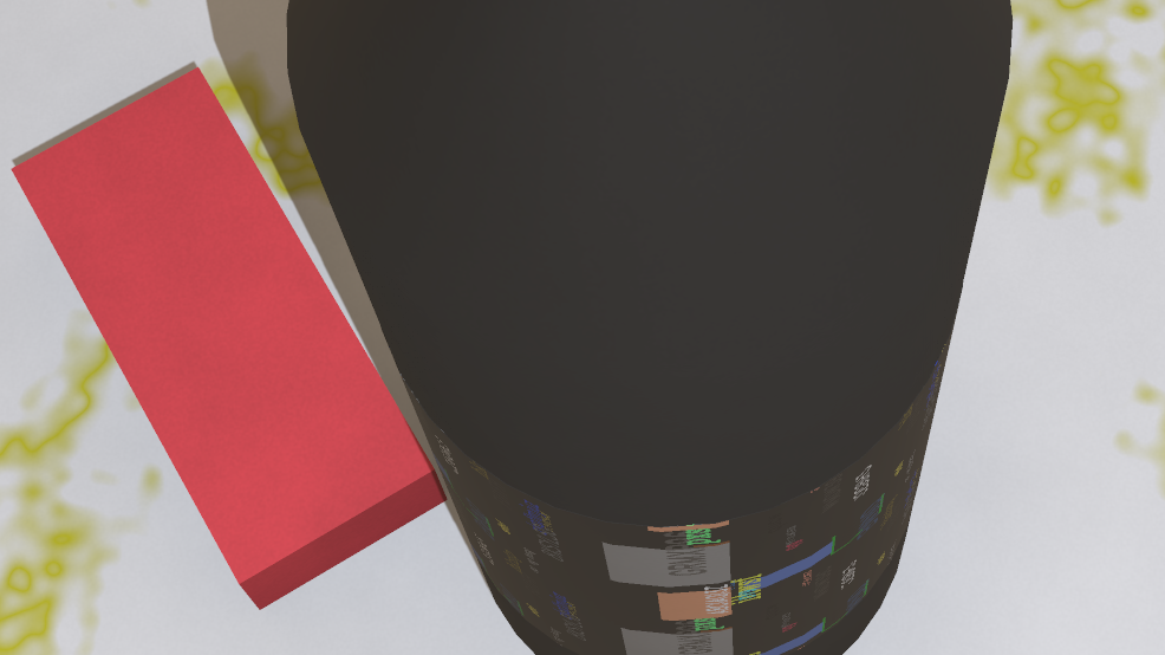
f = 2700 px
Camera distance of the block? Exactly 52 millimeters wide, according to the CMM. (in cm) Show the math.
True span = 5.2 cm (from the question)
Edges: (133, 390), (325, 284)
Span in the image = √((325 − 133)² + (390 − 284)²) = 219 px
Depth = focal length × true span / span in the image = 2700 × 5.2 / 219 = 64.1 cm
